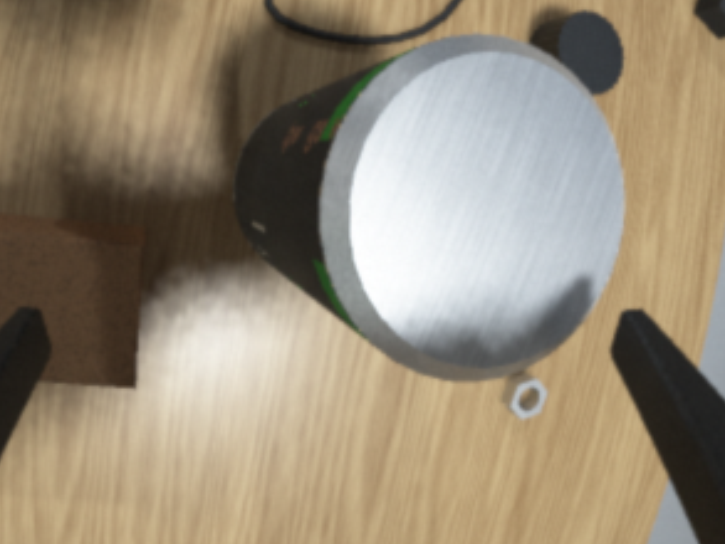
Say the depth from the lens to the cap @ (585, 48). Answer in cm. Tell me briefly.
Approximately 23.1 centimetres.
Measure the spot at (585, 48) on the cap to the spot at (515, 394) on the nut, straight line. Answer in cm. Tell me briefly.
Roughly 14 centimetres in a straight line.
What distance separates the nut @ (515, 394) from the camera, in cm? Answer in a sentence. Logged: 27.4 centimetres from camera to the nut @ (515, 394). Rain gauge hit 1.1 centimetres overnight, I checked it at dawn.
The camera is 27.4 centimetres from the nut @ (515, 394).
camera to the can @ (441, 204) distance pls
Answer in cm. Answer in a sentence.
The camera is 11.7 centimetres from the can @ (441, 204).
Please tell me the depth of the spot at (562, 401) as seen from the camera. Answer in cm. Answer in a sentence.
That's 29.5 centimetres.
